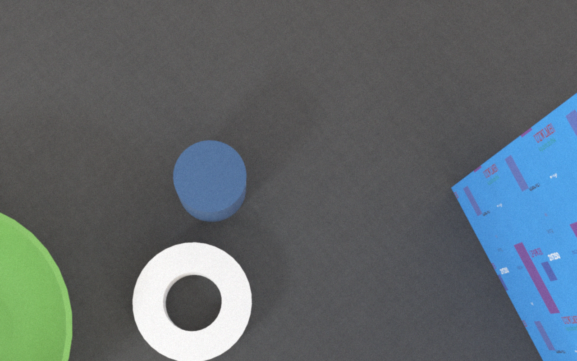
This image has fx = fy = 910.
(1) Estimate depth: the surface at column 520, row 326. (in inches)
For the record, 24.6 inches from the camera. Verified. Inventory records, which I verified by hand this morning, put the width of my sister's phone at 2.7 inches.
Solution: 24.6 inches
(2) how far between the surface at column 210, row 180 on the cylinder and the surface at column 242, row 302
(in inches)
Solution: 3.3 inches
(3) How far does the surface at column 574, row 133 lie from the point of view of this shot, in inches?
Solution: 16.5 inches
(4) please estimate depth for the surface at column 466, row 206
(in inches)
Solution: 24.6 inches
